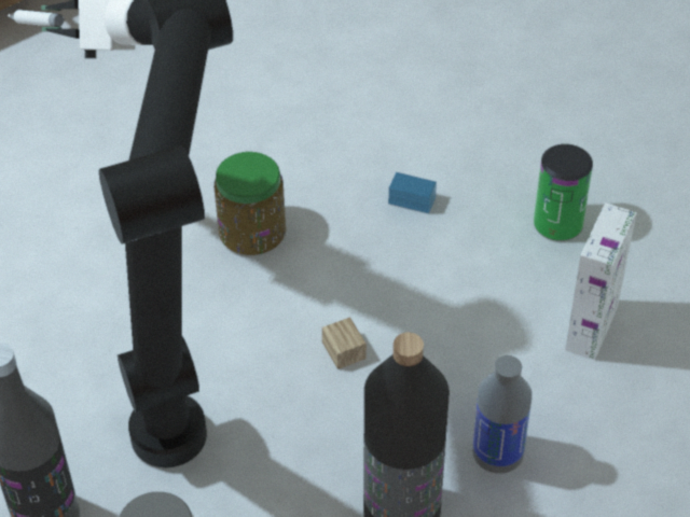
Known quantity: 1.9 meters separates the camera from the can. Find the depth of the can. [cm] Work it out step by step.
Depth ≈ 190.0 cm (your figure)
Answer: 190.0 cm
